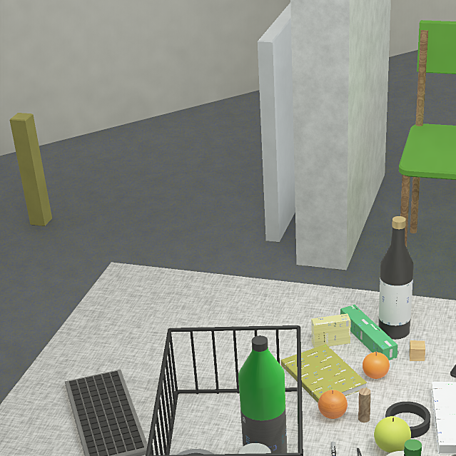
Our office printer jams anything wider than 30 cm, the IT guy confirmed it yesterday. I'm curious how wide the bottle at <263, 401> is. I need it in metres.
0.09
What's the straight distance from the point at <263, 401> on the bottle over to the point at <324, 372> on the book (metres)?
0.4
